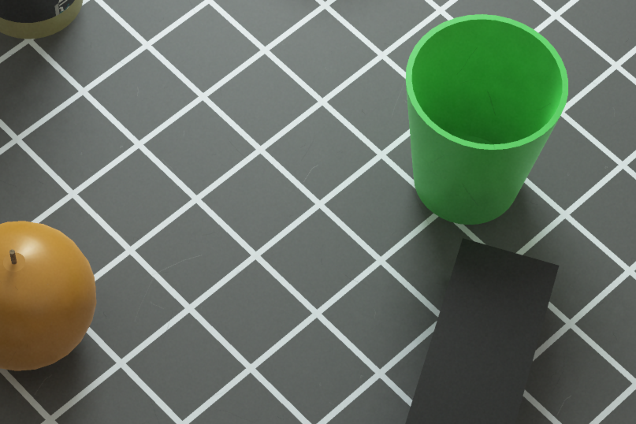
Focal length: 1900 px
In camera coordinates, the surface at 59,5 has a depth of 1.04m.
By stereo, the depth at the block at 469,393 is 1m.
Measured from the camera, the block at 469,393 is 1m away.
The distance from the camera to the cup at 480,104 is 1.11m.
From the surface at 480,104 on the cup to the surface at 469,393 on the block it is 0.19m.
